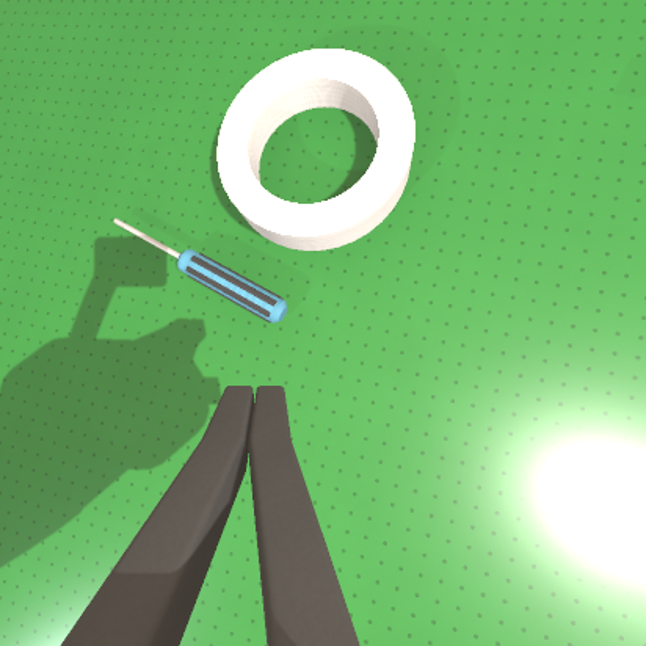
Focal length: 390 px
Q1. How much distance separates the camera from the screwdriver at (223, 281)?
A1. Depth: 9 inches.

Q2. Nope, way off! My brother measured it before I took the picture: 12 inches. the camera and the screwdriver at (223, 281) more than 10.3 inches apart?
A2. Yes.

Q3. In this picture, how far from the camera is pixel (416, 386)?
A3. Depth: 11.6 inches.

